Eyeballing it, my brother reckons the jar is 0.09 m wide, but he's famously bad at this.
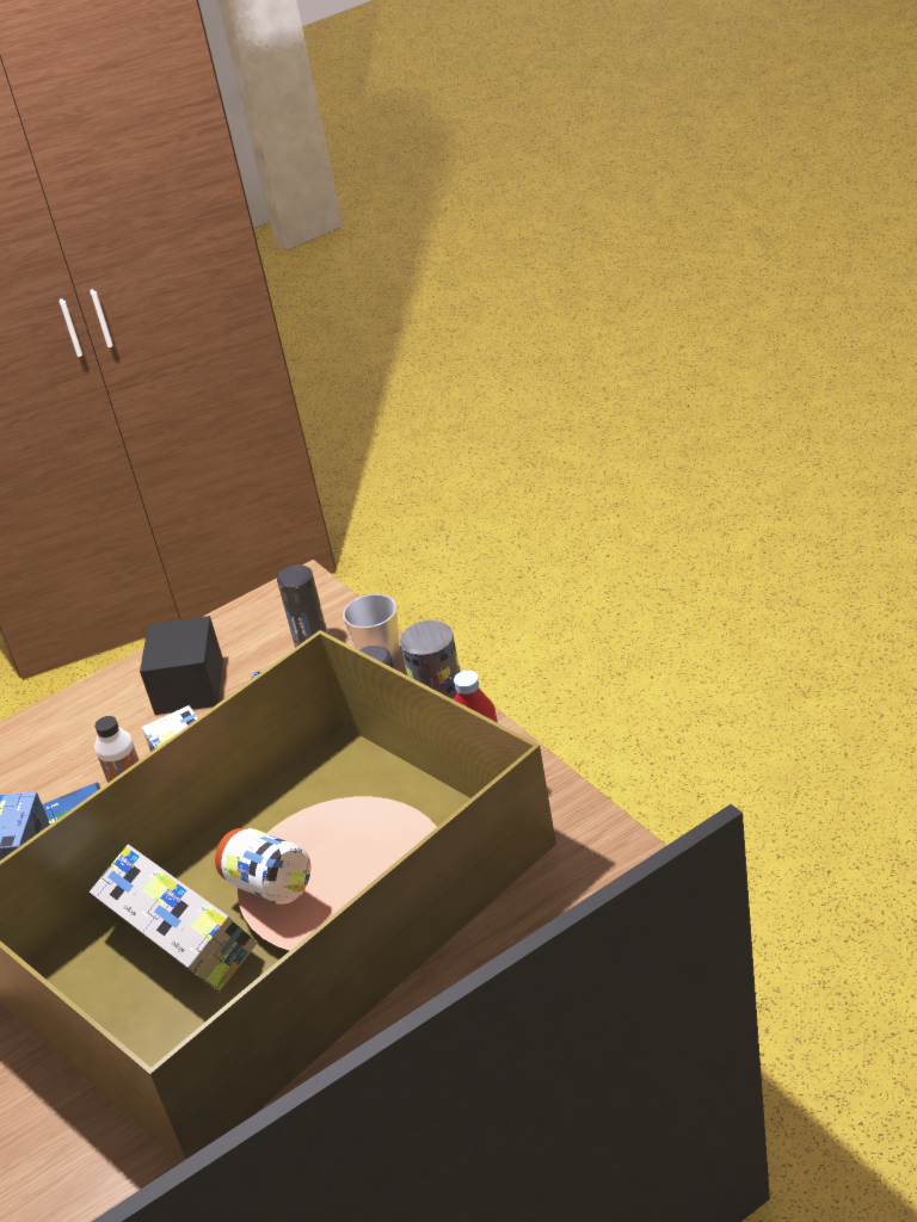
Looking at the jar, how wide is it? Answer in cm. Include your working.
Distance from the camera: about 205.9 cm
Endpoints: (252, 893), (273, 837)
Span in the image = sqrt((273 - 252)^2 + (893 - 837)^2) = 60 px
Focal length: about 1700 px
Real span = distance from the camera * span in the image / focal length = 205.9 * 60 / 1700 = 7.3 cm
